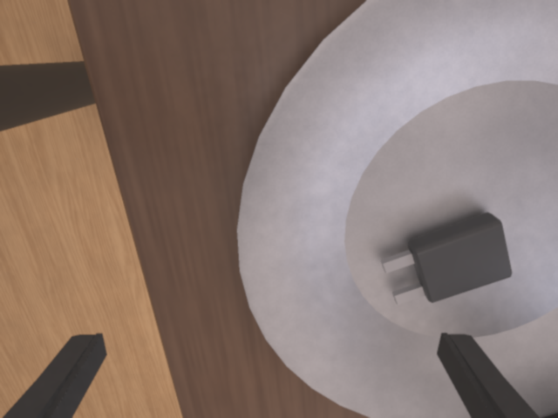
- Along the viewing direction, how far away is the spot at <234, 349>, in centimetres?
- 22.9 cm.
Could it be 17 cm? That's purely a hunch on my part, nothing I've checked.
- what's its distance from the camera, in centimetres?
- 22.9 cm.
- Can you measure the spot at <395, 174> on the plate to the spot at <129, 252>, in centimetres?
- 101.6 cm.
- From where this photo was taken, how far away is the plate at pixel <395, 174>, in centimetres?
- 18.1 cm.
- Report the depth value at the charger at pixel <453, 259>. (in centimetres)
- 18.5 cm.
